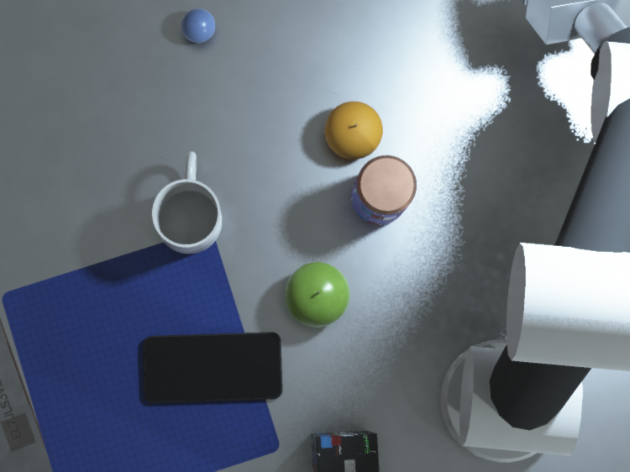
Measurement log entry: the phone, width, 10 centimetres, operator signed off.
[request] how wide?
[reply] 10 centimetres
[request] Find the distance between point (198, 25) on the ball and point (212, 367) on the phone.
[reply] 52 centimetres
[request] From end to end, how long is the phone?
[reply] 21 centimetres
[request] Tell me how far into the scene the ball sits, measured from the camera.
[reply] 265 centimetres
